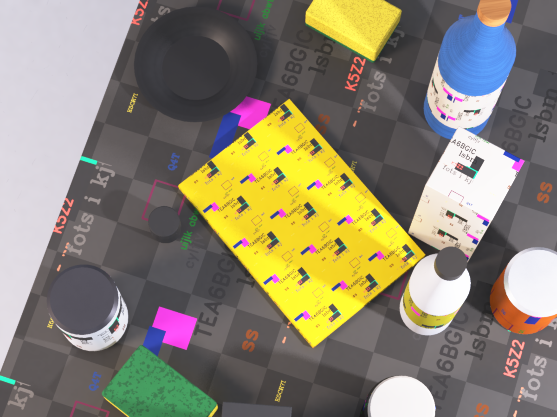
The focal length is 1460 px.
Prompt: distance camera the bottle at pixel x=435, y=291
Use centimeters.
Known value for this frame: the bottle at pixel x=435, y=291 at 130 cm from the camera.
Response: 130

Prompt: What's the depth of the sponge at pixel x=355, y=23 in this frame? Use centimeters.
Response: 150

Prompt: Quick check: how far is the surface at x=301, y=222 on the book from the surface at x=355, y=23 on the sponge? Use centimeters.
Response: 21

